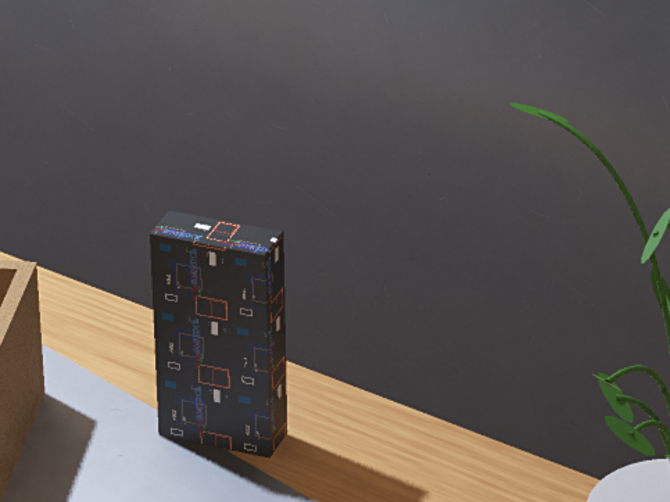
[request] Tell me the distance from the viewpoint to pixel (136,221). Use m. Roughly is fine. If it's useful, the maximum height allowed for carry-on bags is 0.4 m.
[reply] It's roughly 2.9 m from the lens.
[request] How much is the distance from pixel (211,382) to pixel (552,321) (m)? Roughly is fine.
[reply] Estimated: 0.4 m.
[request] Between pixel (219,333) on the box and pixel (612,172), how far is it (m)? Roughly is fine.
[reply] That's roughly 0.4 m.
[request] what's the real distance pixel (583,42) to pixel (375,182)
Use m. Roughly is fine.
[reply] About 0.3 m, straight-line.
